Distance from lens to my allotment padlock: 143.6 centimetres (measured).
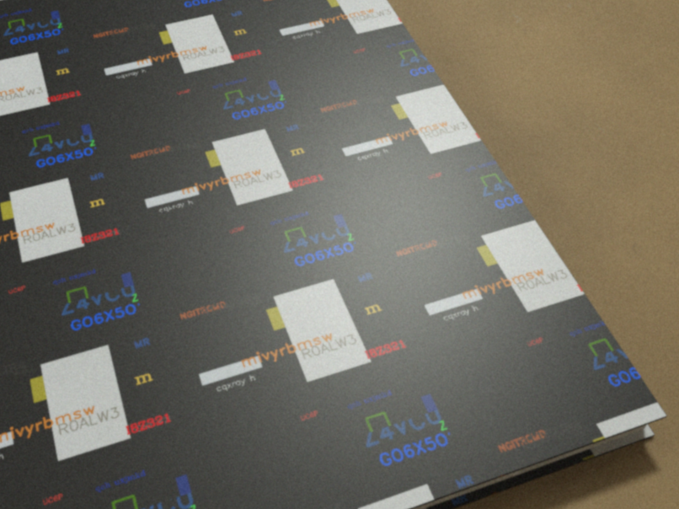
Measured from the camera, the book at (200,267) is 22.1 centimetres away.
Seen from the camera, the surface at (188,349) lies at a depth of 20.6 centimetres.
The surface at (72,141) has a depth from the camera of 24.7 centimetres.
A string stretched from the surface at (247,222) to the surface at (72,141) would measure 5.9 centimetres.
